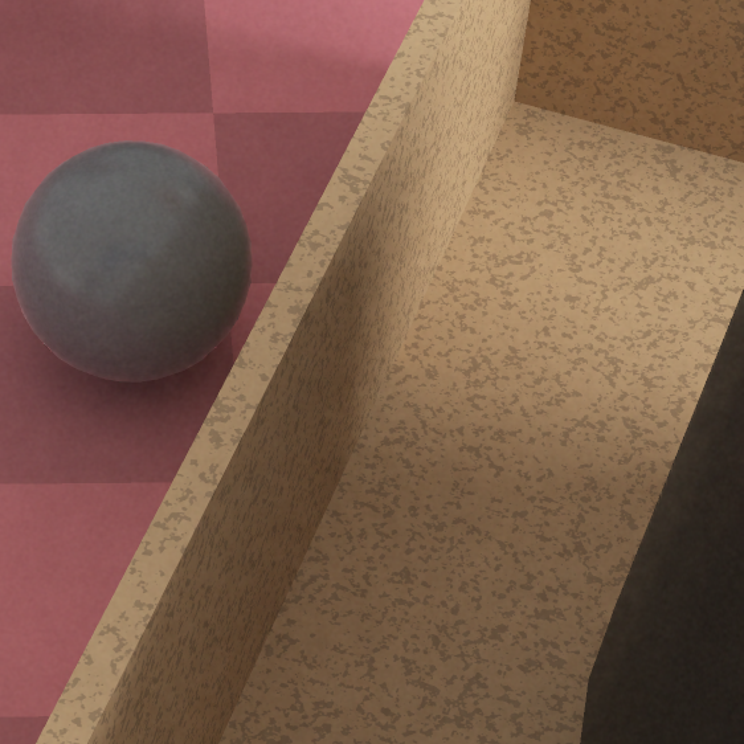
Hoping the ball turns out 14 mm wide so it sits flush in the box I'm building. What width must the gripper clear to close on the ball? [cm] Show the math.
Depth ≈ 43.8 cm
Edges: (12, 261), (250, 261)
Apparent size = 250 - 12 = 238 px
Focal length ≈ 2520 px
Real size = depth × apparent size / focal length = 43.8 × 238 / 2520 = 4.1 cm
